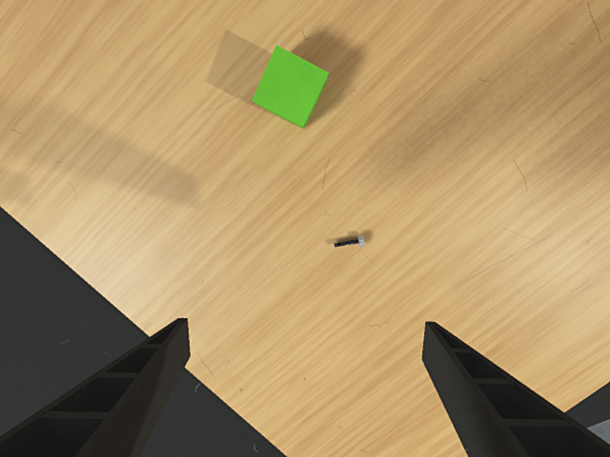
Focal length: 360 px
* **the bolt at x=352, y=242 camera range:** 21 cm
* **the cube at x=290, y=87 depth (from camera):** 17 cm
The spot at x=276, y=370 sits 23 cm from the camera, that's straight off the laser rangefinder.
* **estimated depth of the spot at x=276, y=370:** 23 cm
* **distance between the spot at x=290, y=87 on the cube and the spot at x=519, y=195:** 14 cm
